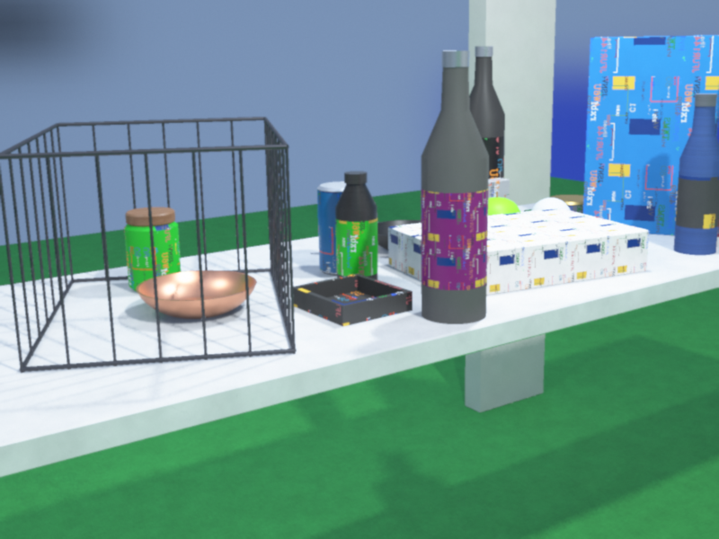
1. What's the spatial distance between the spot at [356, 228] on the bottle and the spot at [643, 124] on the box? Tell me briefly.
Approximately 22.1 inches.
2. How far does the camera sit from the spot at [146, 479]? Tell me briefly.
Estimated at 93.9 inches.
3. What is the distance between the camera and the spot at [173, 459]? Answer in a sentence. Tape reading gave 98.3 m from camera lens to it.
Roughly 98.3 inches. The 98.3 m figure must have the wrong number or unit.
